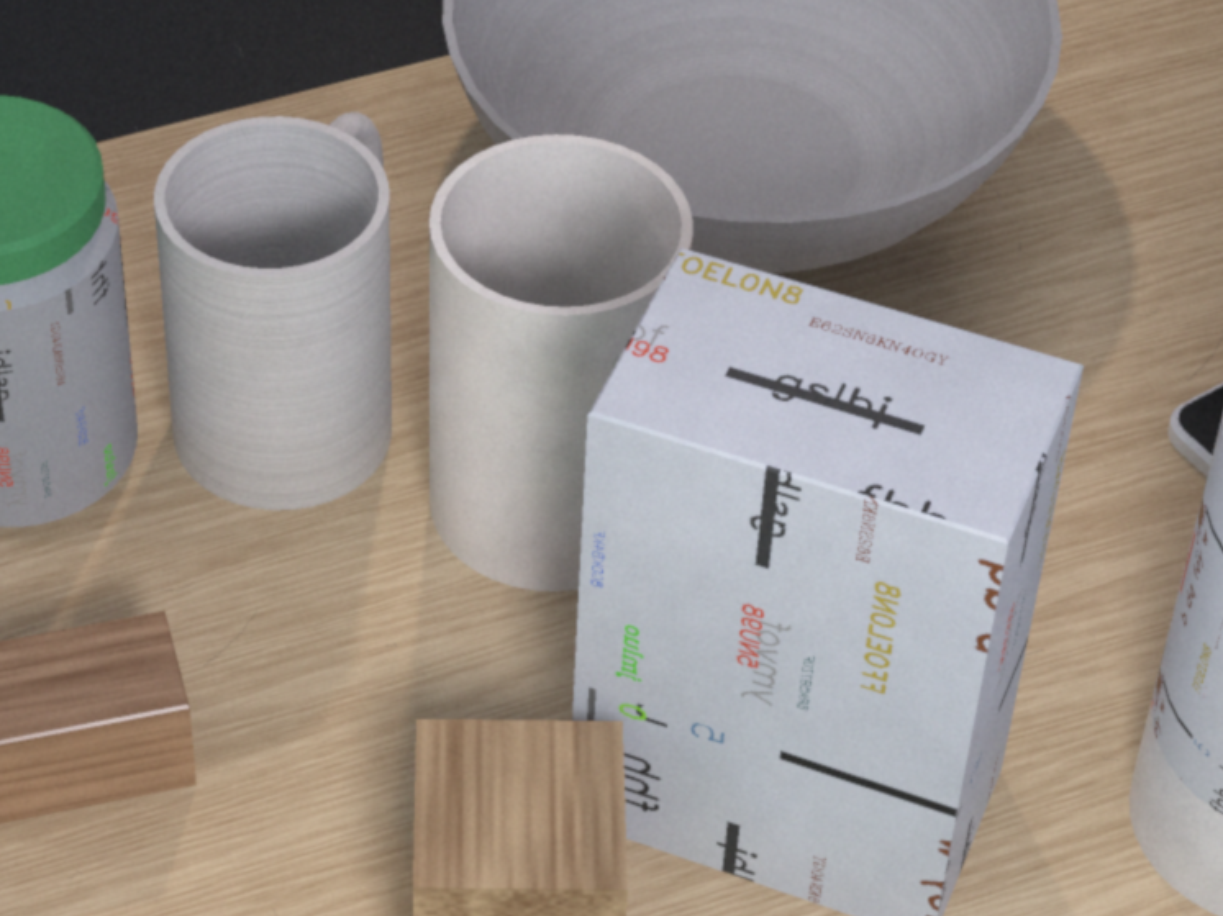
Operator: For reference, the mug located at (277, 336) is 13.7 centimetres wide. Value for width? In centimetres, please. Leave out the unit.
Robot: 13.7
